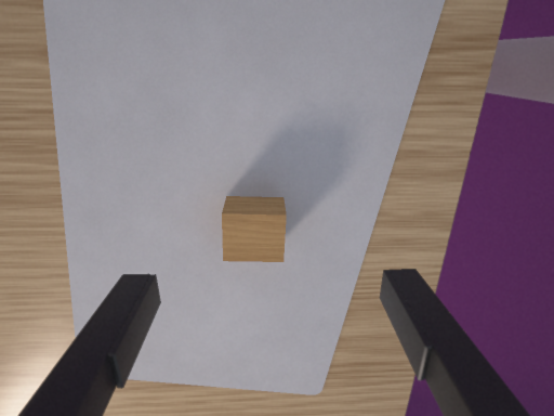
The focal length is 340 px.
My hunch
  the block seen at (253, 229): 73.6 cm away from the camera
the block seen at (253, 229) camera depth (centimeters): 26
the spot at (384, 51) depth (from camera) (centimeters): 24.4
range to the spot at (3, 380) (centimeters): 36.5
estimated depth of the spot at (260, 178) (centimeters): 28
